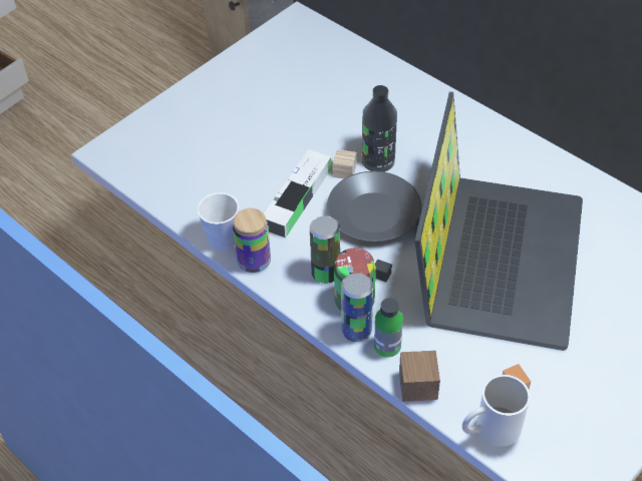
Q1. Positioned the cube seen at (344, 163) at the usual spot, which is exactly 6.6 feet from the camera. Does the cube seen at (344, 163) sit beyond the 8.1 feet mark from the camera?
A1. No

